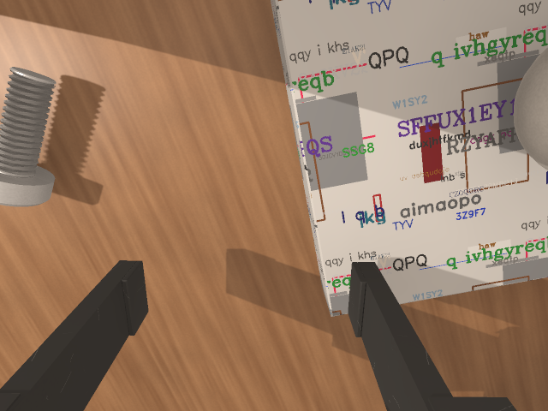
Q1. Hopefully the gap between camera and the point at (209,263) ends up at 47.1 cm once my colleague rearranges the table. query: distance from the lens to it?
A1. 18 cm

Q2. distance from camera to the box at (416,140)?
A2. 13.6 cm

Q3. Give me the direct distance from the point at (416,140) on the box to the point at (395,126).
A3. 1 cm

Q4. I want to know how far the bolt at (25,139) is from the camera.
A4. 14.3 cm

